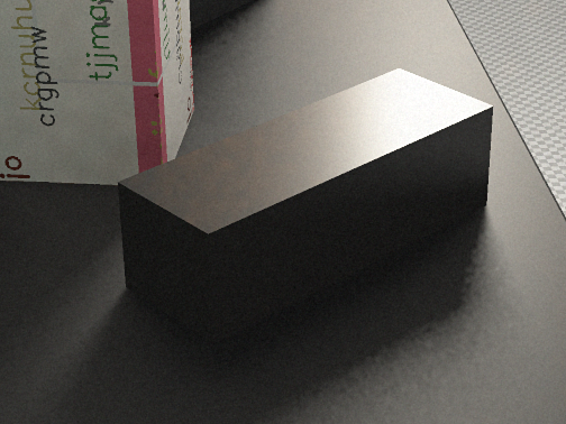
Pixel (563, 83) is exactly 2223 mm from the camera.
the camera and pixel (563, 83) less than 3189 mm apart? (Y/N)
Y
